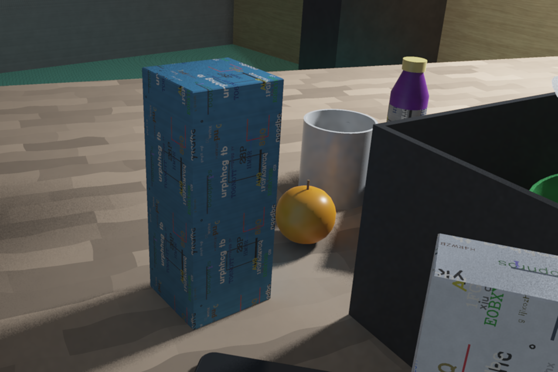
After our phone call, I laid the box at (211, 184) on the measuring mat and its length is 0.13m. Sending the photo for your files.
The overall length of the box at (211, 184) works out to 0.13m.
